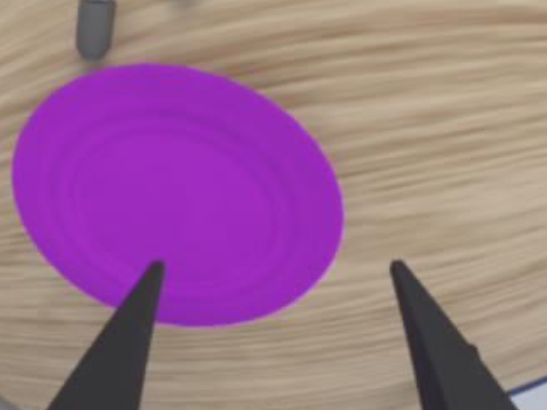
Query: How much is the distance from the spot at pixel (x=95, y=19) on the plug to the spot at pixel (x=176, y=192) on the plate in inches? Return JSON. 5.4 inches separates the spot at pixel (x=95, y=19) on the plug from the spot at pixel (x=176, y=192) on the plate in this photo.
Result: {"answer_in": 5.4}
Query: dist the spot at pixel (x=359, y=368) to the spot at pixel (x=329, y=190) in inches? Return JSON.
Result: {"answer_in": 13.3}
